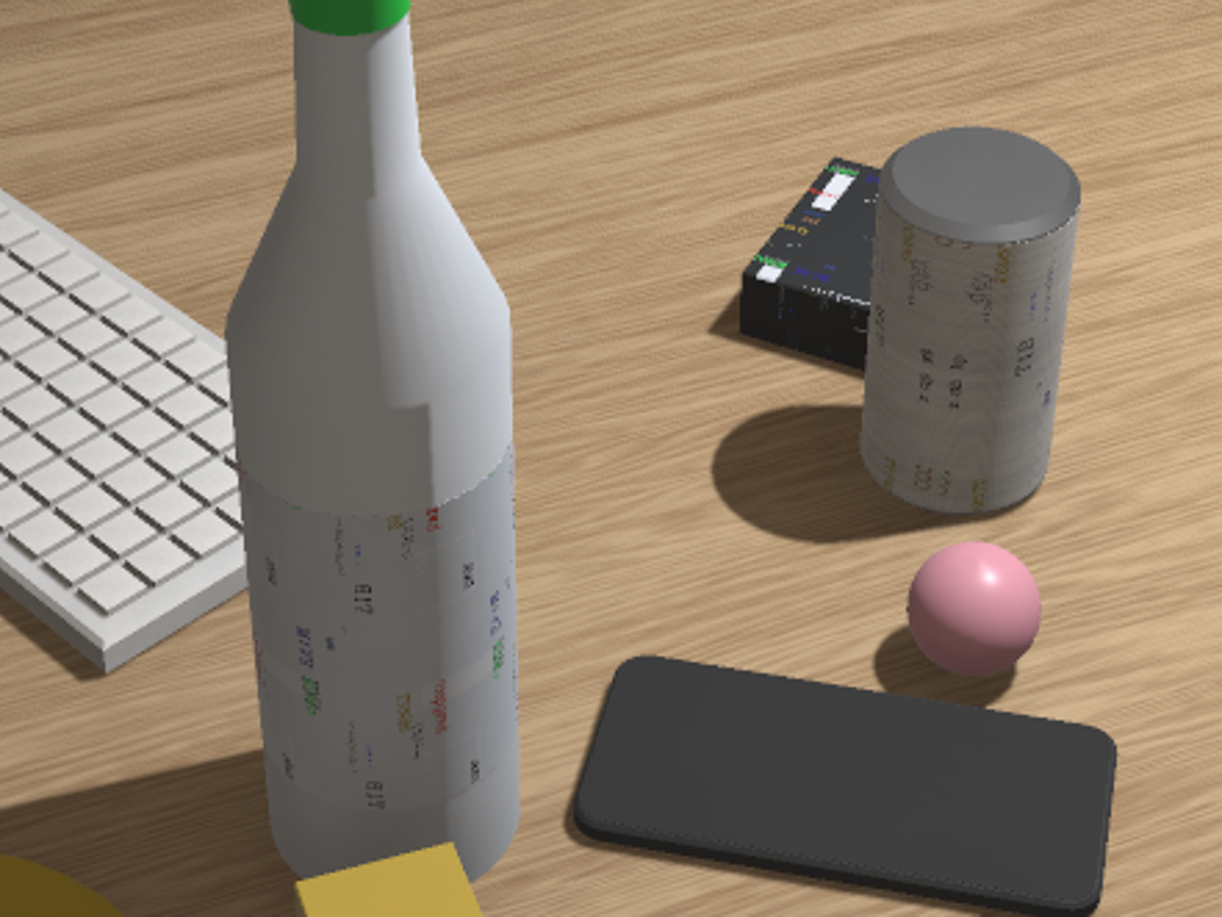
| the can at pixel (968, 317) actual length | 133 millimetres |
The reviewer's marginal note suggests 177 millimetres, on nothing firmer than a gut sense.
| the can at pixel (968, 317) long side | 133 millimetres |
